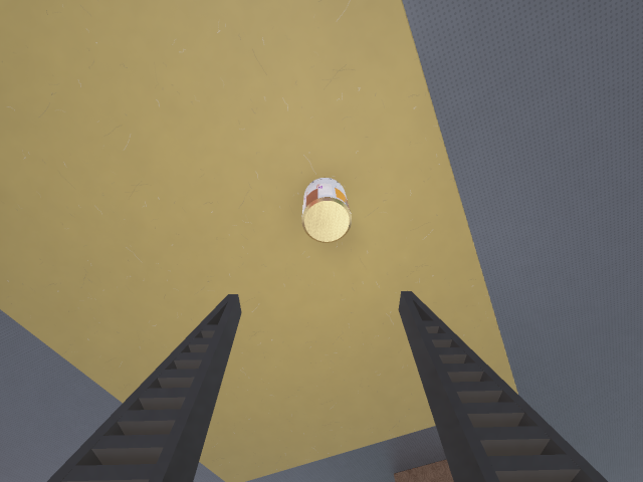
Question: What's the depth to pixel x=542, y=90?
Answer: approximately 108.8 centimetres

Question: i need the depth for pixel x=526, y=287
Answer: approximately 150.3 centimetres

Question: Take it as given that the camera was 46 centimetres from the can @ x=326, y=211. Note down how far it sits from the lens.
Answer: 46 centimetres

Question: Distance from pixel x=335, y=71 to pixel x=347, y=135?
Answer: approximately 9.9 centimetres

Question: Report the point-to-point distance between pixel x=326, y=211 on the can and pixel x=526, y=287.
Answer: approximately 162.1 centimetres

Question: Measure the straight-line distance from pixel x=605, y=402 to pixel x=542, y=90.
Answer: approximately 225.1 centimetres

